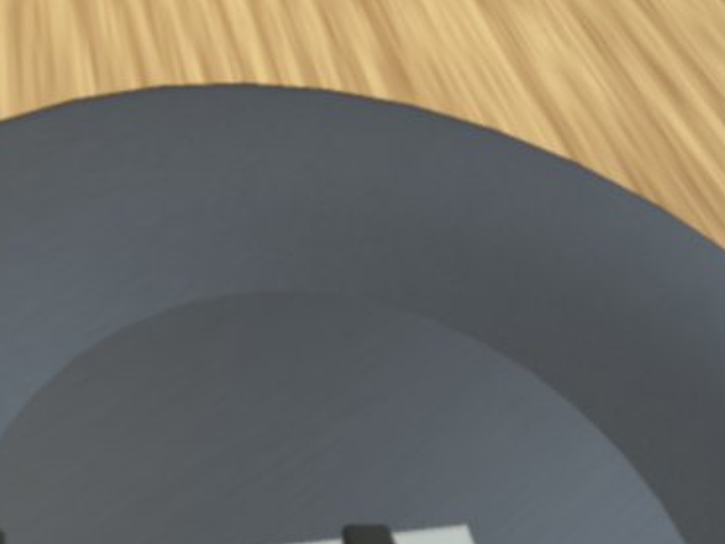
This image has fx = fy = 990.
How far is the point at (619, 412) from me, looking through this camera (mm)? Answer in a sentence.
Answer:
It's about 212 mm away.
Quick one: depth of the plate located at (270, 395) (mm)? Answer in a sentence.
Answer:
It's about 193 mm away.
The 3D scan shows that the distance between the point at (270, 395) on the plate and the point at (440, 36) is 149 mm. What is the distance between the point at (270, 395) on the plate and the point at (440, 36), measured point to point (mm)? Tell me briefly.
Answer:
Based on your figure, 149 mm.
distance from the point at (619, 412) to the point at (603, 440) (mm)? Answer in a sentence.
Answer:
It comes to 7 mm.
